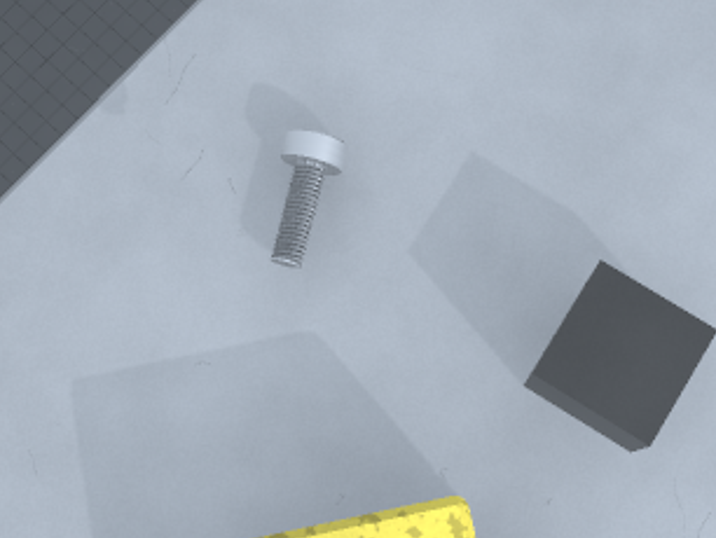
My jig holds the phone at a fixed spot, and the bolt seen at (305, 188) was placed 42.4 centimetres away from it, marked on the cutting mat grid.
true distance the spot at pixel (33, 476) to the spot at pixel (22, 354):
4 centimetres
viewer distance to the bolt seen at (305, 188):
42.4 centimetres
